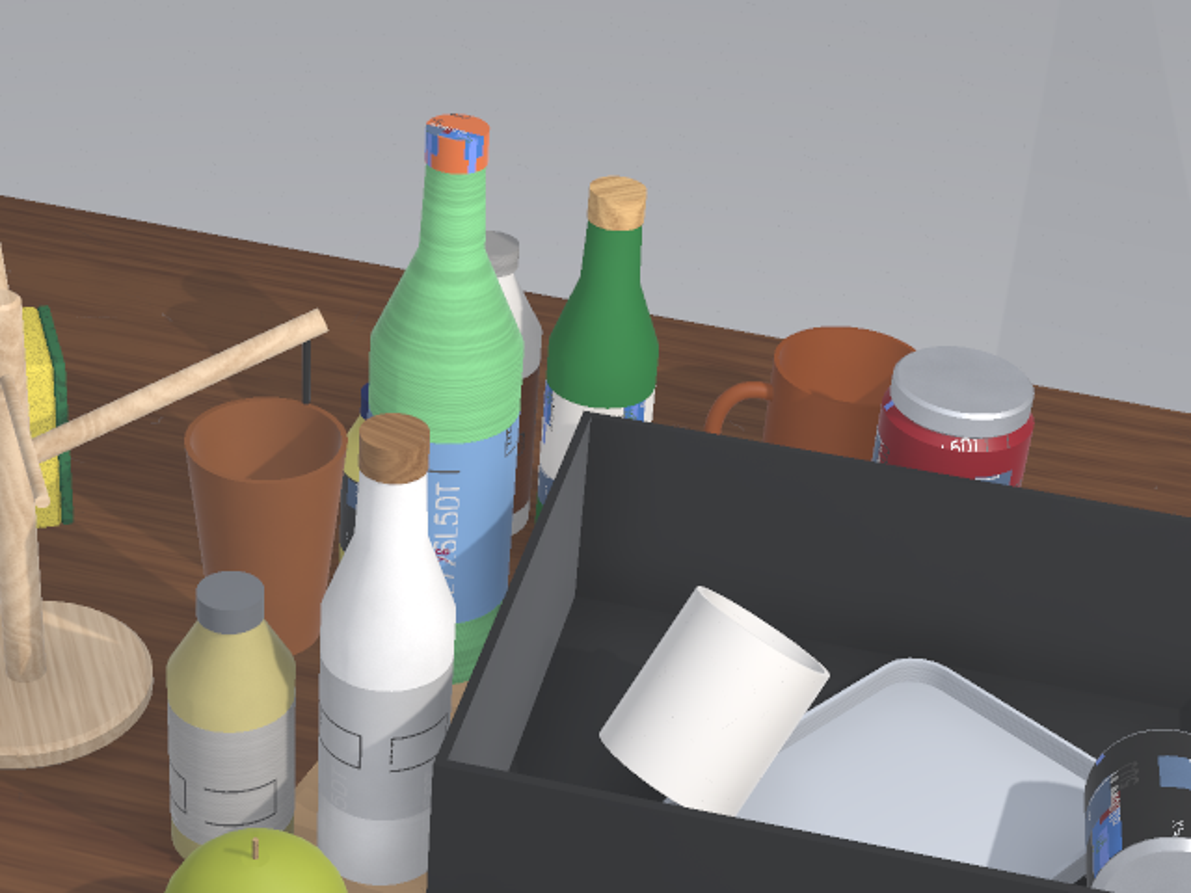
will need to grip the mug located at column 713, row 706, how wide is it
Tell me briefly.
7.4 cm wide.
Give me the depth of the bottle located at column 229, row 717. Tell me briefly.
Close to 99.4 cm.
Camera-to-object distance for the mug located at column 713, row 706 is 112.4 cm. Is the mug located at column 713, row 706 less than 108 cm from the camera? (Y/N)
N.
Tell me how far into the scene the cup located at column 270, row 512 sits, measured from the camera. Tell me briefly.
That's 114.2 cm.
